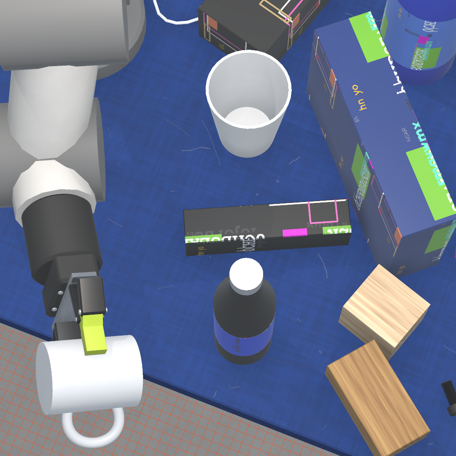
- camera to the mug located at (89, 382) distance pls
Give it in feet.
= 4.2
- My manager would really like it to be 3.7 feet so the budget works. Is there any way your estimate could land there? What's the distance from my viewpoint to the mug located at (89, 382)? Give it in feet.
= 4.2
